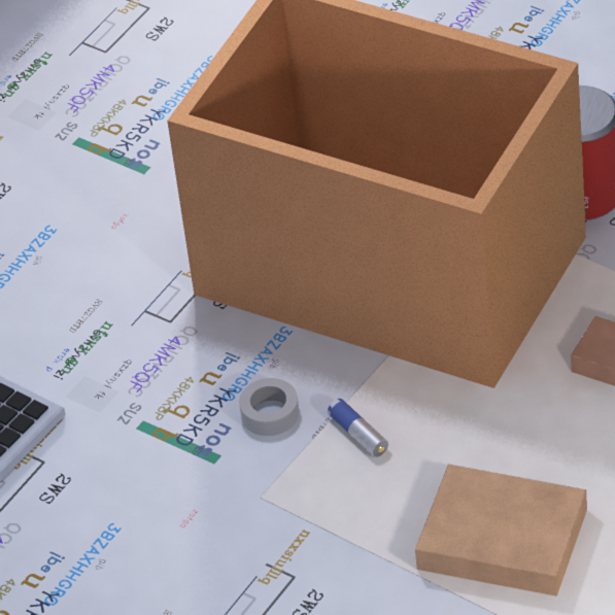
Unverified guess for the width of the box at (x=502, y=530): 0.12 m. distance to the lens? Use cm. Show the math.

Real size: about 12.7 cm
Opposite edges: (429, 515), (574, 543)
Size in the image = sqrt((574 - 429)^2 + (543 - 515)^2) = 148 px
Focal length: about 3700 px
Distance = focal length * real size / size in the image = 3700 * 12.7 / 148 = 317.5 cm
